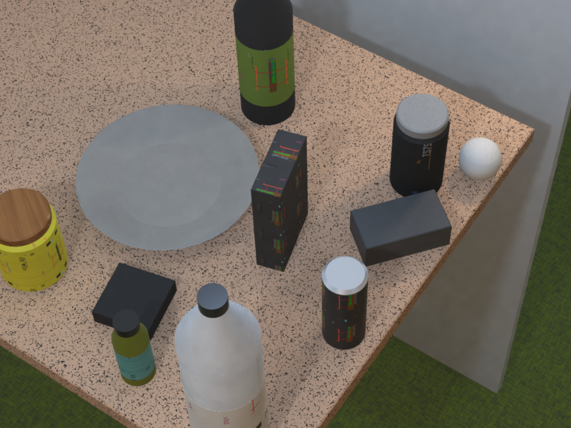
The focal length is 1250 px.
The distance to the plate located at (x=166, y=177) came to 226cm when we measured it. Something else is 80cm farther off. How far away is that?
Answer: 306cm
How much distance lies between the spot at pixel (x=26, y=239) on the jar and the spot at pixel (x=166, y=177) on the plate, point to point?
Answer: 34cm
